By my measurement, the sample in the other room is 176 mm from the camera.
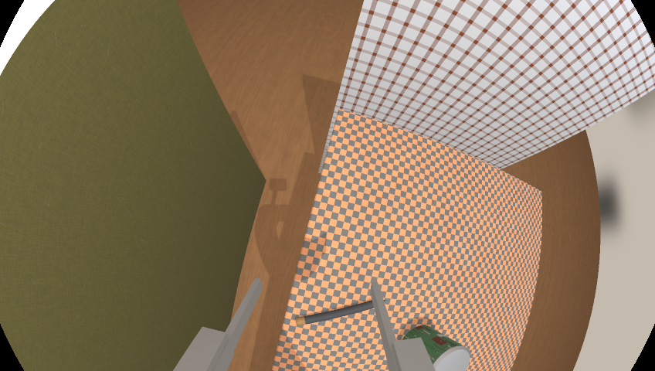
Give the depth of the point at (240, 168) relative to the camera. about 727 mm
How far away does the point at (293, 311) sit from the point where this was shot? about 297 mm
